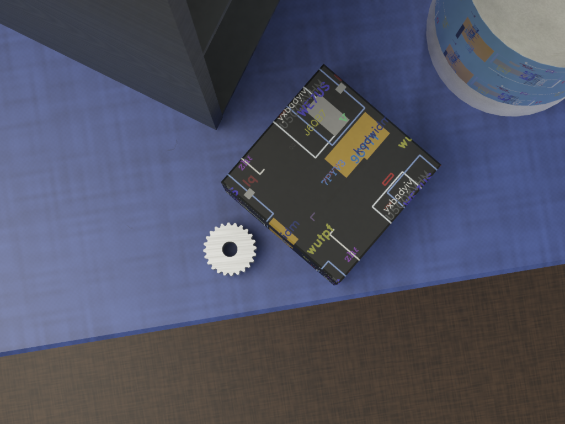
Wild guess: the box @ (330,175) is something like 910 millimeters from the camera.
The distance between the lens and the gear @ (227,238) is 695 millimeters.
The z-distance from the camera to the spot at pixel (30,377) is 1503 millimeters.
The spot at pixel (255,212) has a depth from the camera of 658 millimeters.
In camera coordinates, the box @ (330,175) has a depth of 652 millimeters.
